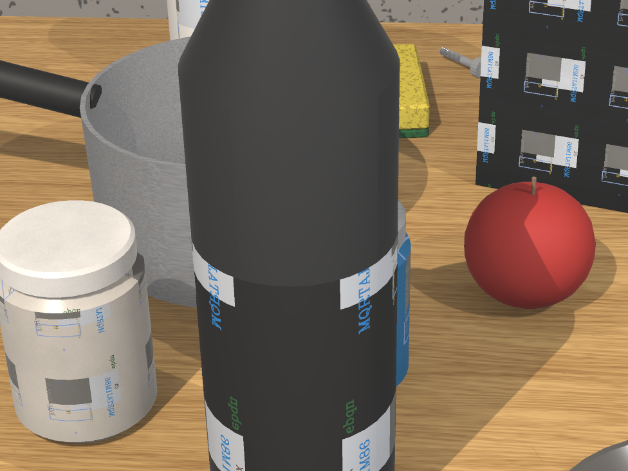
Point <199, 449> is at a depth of 73.4 cm.
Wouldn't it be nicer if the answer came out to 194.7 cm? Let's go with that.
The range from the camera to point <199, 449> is 73.4 cm.
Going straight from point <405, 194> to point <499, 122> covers 7.7 cm.
